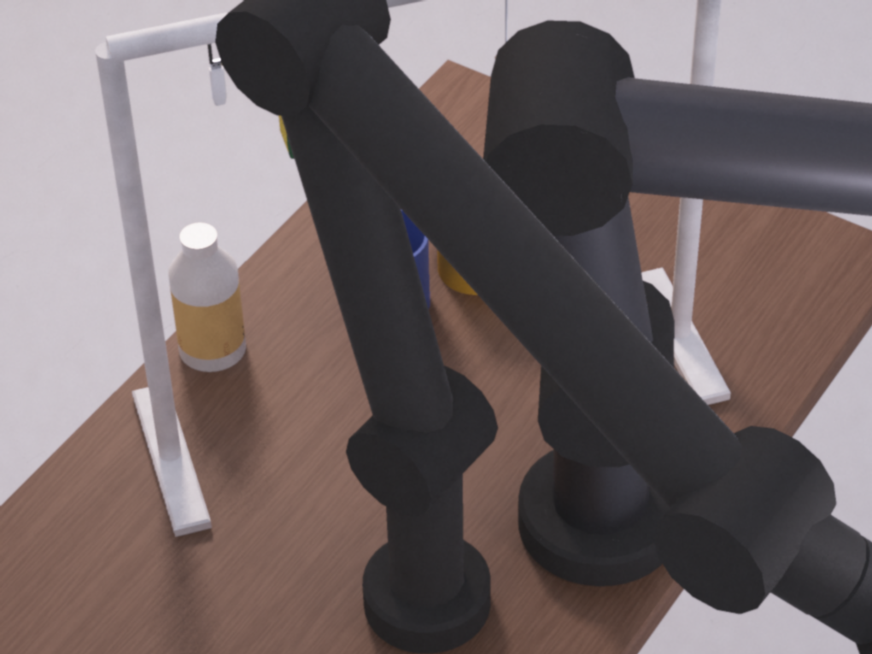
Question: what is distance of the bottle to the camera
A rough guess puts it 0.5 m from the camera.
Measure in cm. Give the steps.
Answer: True size: about 5.7 cm
Endpoints: (172, 301), (240, 293)
Size in pixels = sqrt((240 - 172)^2 + (301 - 293)^2) = 68 px
Focal length: about 2300 px
Depth = focal length * true size / size in pixels = 2300 * 5.7 / 68 = 192.8 cm
